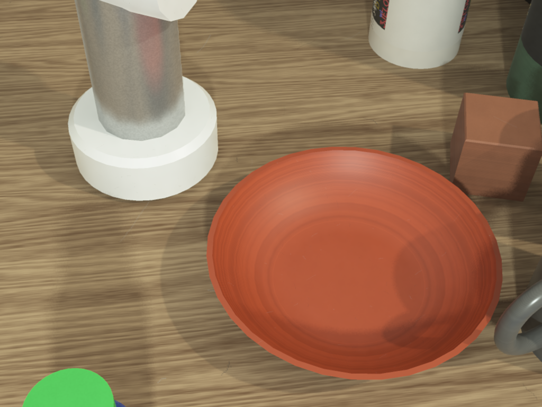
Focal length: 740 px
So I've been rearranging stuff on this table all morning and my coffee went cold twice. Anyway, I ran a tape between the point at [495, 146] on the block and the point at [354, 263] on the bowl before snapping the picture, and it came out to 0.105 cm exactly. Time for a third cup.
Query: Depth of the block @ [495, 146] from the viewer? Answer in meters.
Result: Around 0.42 m.
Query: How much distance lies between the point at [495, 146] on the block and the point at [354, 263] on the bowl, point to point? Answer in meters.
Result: It looks closer to 0.105 m, so I'd double-check that 0.105 cm.
